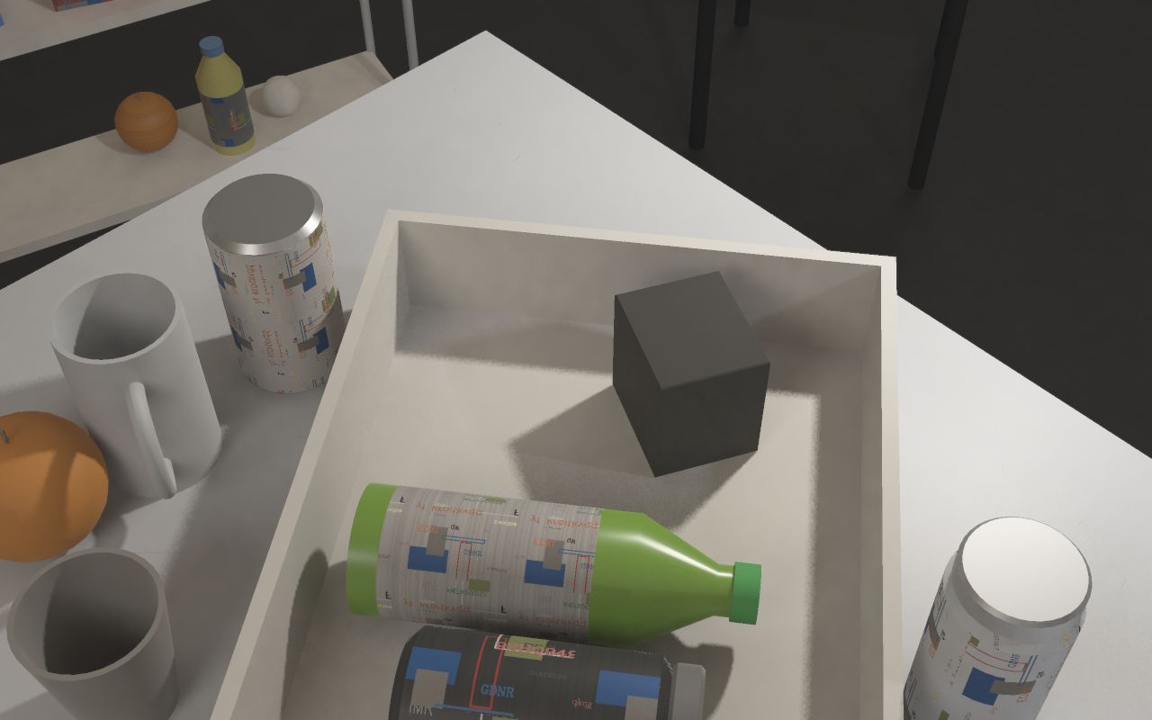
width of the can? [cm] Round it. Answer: 6 cm
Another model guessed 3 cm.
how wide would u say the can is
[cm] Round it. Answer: 6 cm
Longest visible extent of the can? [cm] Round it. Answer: 13 cm
